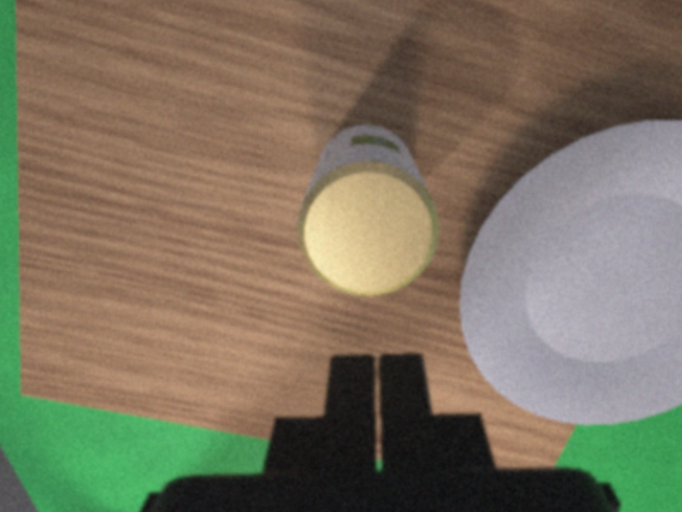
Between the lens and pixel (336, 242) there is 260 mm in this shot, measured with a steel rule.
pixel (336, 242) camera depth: 260 mm
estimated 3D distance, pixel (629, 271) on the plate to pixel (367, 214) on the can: 291 mm
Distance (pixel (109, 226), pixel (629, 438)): 551 mm
